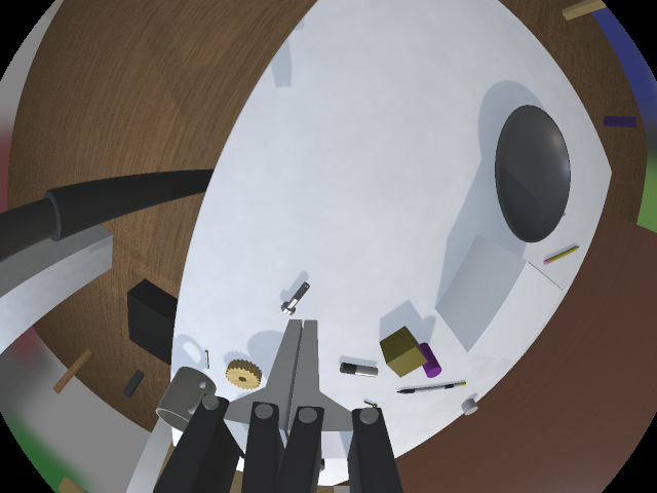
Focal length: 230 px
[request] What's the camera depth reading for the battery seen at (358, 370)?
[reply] 264mm
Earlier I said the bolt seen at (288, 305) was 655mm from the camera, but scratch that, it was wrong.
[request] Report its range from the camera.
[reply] 229mm
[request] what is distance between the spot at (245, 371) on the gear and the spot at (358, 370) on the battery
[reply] 147mm
